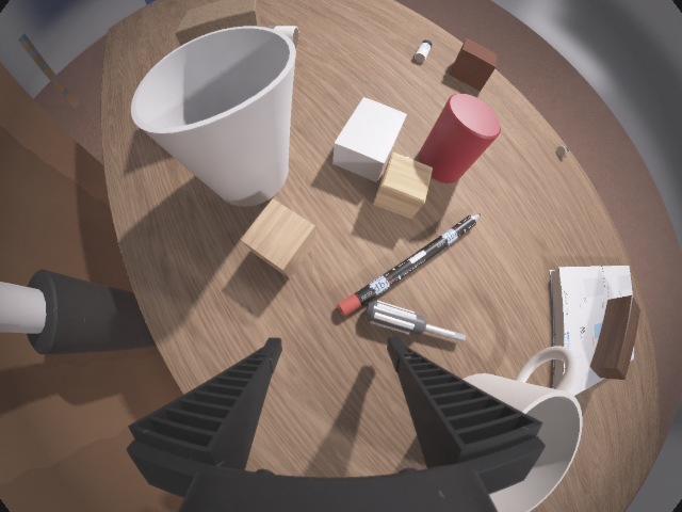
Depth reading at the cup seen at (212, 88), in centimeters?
13.8 cm
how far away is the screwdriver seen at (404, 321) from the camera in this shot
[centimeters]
16.3 cm
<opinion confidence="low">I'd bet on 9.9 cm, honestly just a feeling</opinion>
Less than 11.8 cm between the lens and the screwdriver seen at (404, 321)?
nope
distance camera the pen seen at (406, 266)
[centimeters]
17.8 cm
